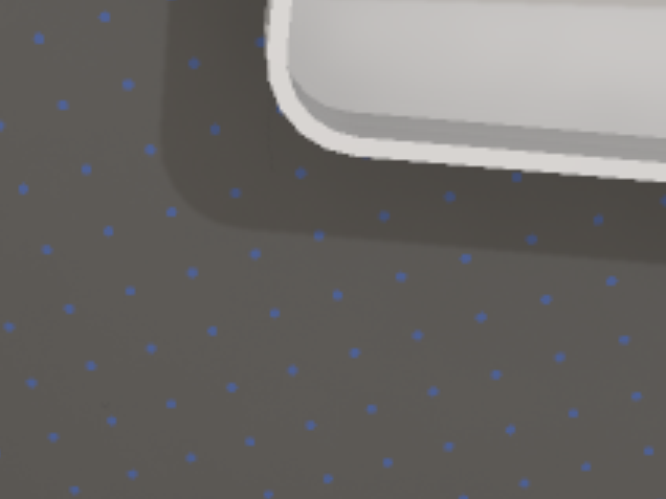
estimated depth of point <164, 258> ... 17.7 cm.
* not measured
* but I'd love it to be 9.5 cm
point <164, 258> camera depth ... 17.7 cm.
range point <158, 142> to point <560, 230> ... 6 cm.
